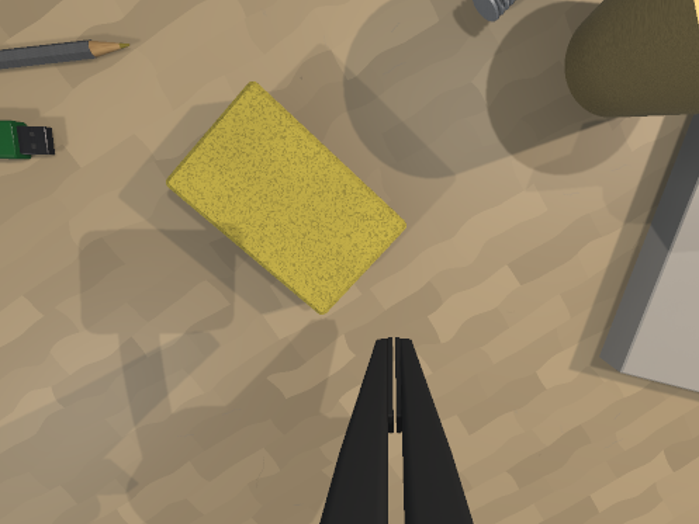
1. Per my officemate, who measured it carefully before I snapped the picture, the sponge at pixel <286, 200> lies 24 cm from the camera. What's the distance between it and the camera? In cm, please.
24 cm
